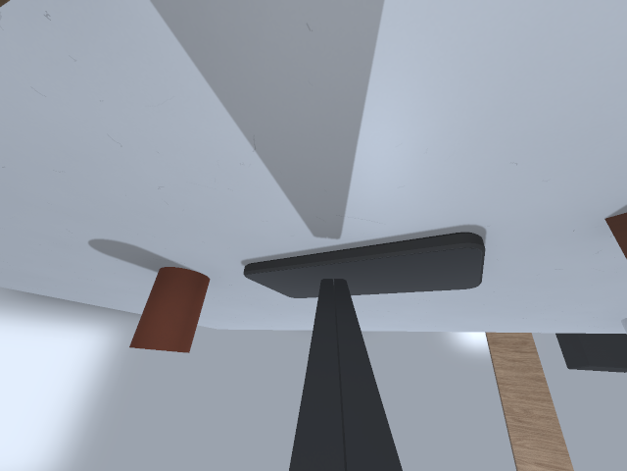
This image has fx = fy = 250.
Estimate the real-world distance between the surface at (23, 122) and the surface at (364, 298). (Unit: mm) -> 237 mm
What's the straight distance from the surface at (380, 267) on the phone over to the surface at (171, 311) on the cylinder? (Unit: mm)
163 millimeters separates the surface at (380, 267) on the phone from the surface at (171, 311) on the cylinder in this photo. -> 163 mm
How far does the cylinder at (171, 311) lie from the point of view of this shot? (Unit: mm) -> 194 mm
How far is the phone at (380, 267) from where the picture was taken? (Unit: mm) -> 149 mm
